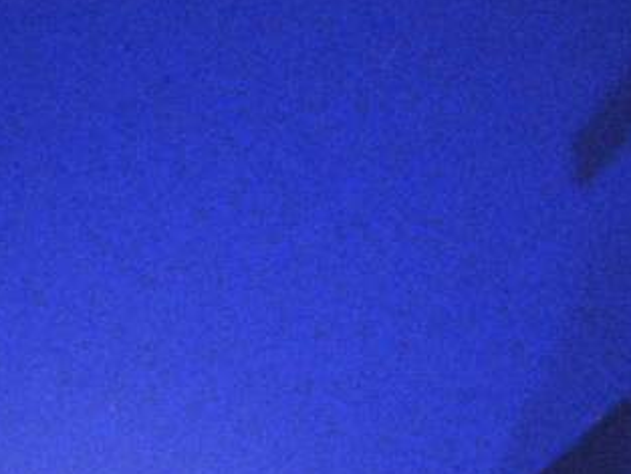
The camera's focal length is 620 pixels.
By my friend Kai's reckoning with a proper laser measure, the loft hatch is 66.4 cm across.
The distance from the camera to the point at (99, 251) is 23.2 cm.
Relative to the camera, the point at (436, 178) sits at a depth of 23.5 cm.
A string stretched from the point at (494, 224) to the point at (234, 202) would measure 9.9 cm.
